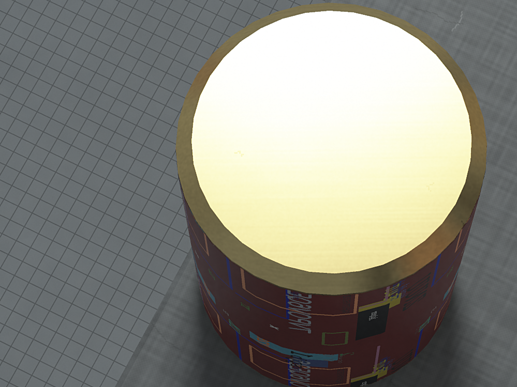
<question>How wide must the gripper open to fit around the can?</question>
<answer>7.3 centimeters</answer>
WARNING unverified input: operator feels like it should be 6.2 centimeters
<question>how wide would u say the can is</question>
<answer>7.3 centimeters</answer>
